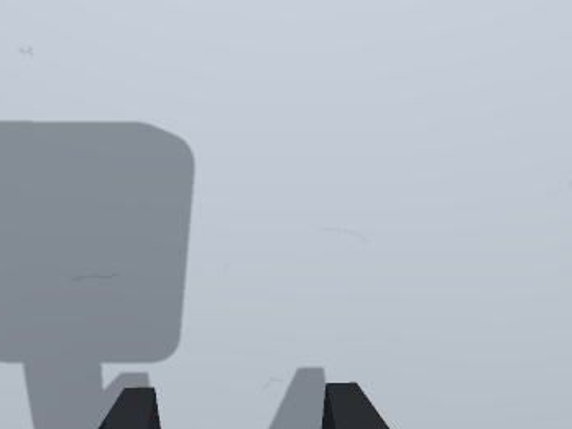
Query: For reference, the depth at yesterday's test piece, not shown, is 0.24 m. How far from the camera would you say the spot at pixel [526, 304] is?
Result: 0.14 m.
